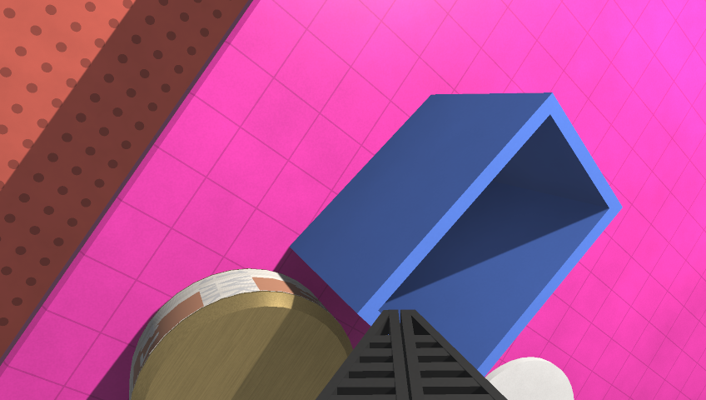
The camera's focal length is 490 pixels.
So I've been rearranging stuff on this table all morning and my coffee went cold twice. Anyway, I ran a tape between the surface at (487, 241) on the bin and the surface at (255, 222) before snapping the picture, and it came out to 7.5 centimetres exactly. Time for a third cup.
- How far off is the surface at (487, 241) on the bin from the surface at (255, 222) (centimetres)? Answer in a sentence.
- In the real scene, the surface at (487, 241) on the bin and the surface at (255, 222) are separated by 7.5 centimetres, point to point.
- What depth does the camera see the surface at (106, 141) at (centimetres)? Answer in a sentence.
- The distance from the camera to the surface at (106, 141) is 54 centimetres.
